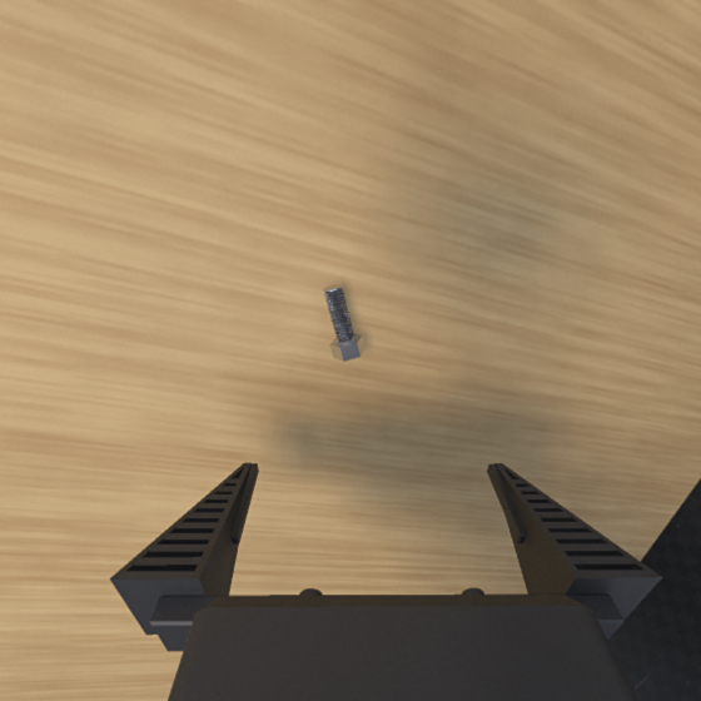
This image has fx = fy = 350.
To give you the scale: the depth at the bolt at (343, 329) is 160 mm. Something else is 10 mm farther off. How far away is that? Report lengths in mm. 170 mm.
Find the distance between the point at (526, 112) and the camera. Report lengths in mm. 149 mm.
